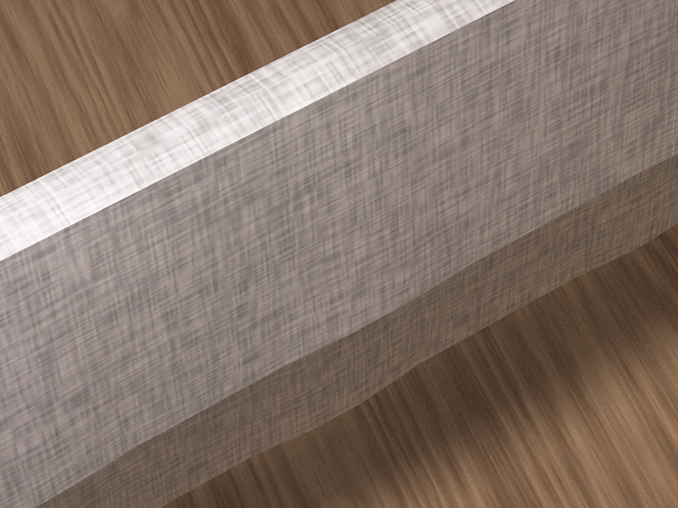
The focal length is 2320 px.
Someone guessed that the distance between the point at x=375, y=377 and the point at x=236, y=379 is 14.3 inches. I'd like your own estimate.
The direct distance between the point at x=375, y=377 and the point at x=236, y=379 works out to 4 inches.
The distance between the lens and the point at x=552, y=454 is 32.1 inches.
